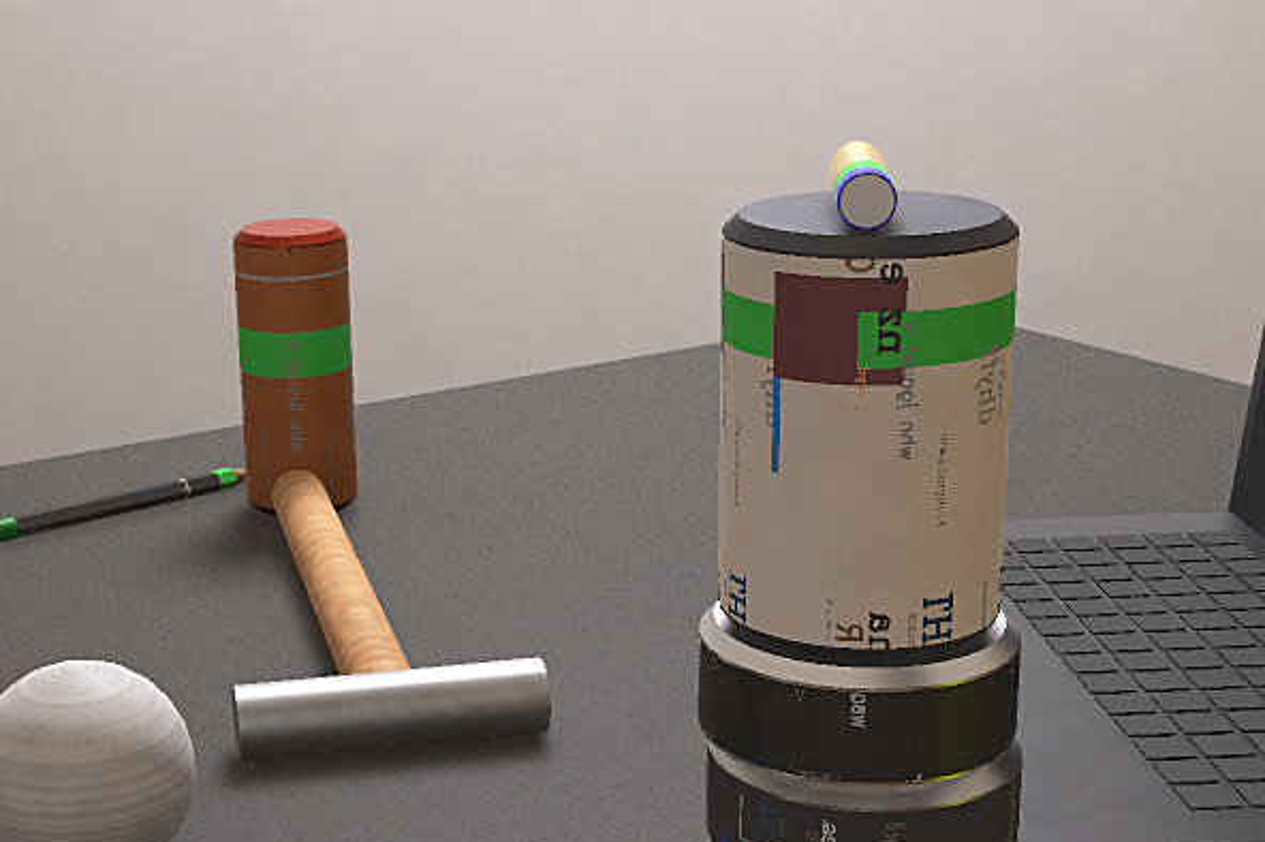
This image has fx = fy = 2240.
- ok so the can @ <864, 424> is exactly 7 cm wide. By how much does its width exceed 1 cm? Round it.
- That would be 6 cm.
